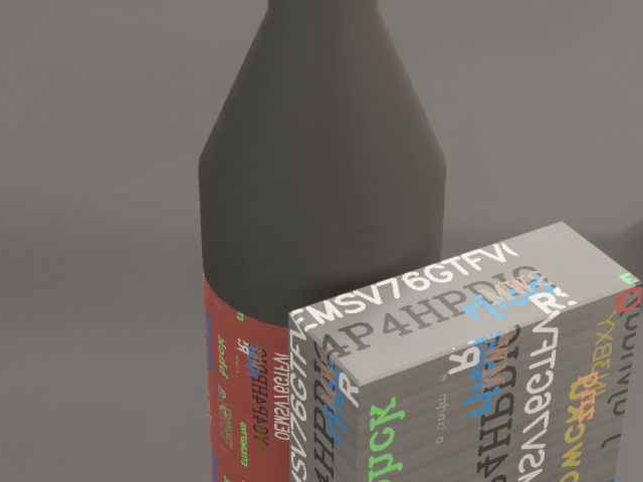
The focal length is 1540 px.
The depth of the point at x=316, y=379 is 17.1 in.
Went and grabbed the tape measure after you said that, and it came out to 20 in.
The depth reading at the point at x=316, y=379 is 20 in.
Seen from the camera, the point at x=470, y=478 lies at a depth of 21 in.
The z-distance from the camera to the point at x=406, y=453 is 20 in.
